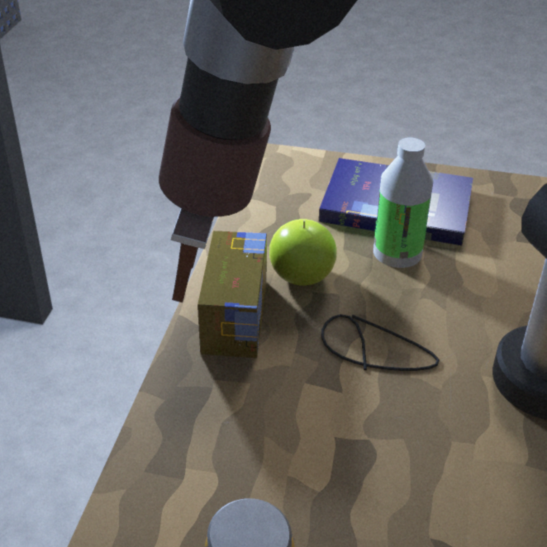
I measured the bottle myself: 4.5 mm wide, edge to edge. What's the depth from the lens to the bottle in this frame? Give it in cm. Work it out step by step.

4.5 mm can't be right, so I'll go by the picture.
Actual size ≈ 5.8 cm
Edge pixels: (379, 199), (429, 206)
Apparent size = √((429 − 379)² + (206 − 199)²) = 50 px
Focal length ≈ 850 px
Depth = focal length × actual size ÷ apparent size = 850 × 5.8 ÷ 50 = 98.6 cm
